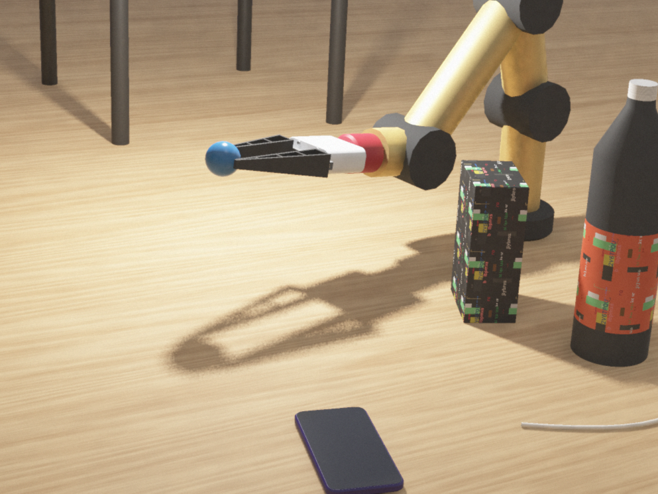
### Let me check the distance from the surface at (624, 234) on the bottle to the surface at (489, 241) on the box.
Around 0.17 m

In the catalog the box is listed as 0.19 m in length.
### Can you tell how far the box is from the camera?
Around 1.51 m

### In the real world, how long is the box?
0.19 m

